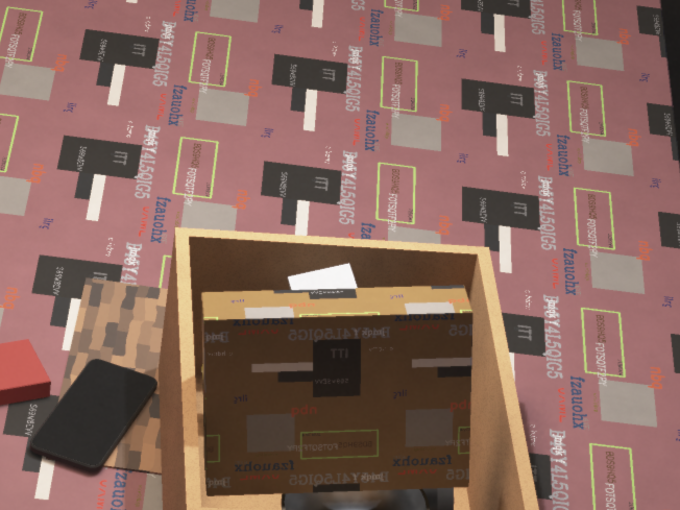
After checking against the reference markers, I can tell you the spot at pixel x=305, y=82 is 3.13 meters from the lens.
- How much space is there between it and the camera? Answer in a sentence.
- It's 3.13 meters away.
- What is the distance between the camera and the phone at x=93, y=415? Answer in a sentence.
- That's 2.6 meters.
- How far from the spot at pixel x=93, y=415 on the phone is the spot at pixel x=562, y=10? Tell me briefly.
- Straight line: 0.99 meters.
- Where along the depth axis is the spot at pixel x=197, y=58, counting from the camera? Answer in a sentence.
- That's 3.14 meters.
